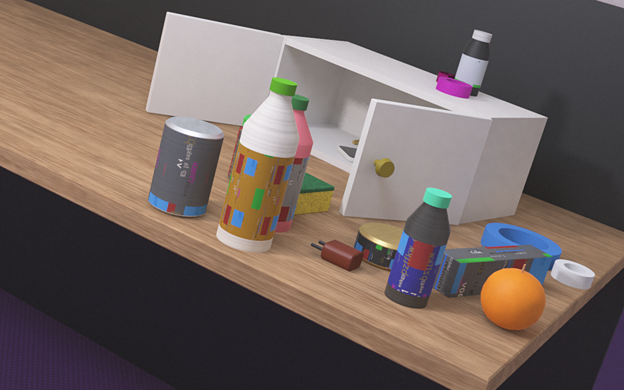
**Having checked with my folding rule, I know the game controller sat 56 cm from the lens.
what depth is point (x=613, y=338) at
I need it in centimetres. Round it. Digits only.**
334

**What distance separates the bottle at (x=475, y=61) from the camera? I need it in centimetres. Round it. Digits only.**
155

